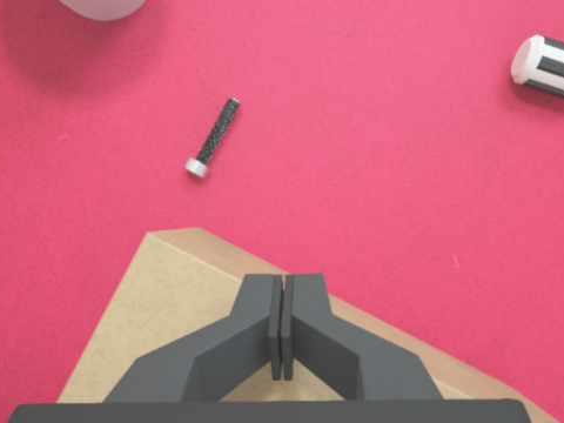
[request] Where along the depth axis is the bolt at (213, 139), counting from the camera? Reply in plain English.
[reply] The bolt at (213, 139) has a depth from the camera of 244 mm.
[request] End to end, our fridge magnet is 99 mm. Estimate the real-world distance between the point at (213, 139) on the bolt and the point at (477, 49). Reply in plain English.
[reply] The vector from the point at (213, 139) on the bolt to the point at (477, 49) has a length of 149 mm.
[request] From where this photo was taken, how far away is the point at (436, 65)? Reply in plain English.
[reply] In camera coordinates, the point at (436, 65) has a depth of 253 mm.
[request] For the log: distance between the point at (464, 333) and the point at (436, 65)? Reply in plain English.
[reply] The point at (464, 333) and the point at (436, 65) are 144 mm apart.
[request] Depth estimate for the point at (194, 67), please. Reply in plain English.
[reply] The camera depth at the point at (194, 67) is 253 mm.
